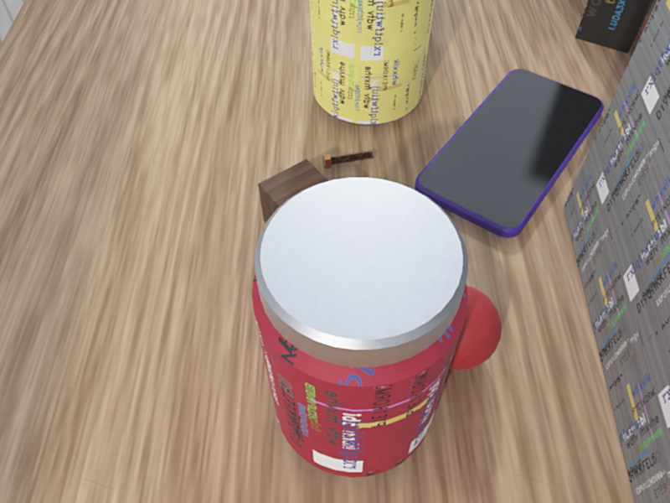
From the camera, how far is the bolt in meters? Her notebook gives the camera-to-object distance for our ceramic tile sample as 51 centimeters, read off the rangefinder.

Approximately 0.368 metres.

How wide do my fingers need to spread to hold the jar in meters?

About 0.065 metres.

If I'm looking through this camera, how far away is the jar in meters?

The camera is 0.17 metres from the jar.

